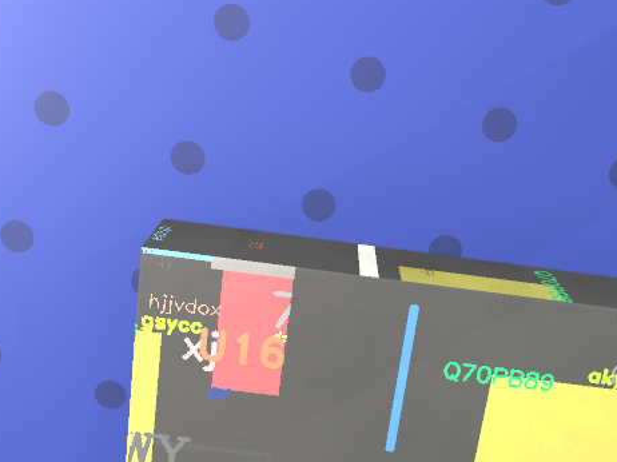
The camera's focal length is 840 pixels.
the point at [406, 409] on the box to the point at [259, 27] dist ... 134 millimeters
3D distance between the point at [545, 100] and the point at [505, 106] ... 13 millimeters
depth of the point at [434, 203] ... 291 millimeters
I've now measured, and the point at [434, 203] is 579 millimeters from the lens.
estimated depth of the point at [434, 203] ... 579 millimeters
